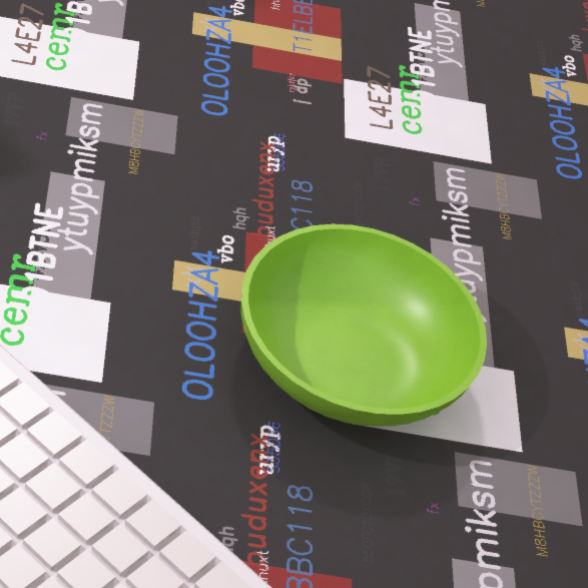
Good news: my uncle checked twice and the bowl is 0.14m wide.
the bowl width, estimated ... 0.14m
